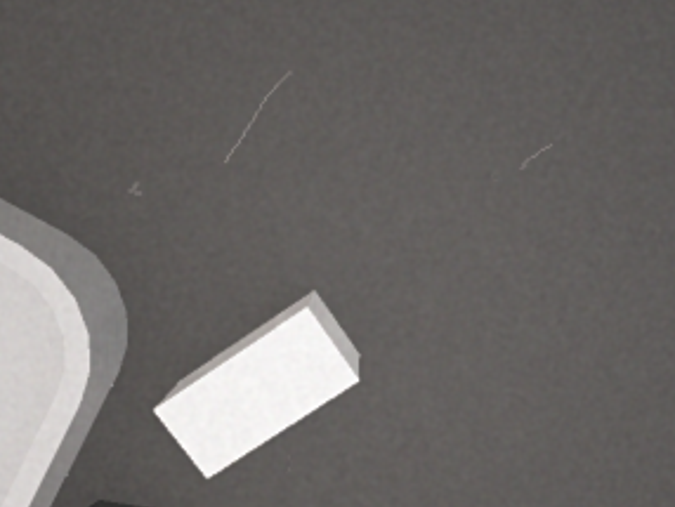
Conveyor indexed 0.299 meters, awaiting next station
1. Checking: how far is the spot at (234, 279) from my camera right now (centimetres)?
21 centimeters from the camera.
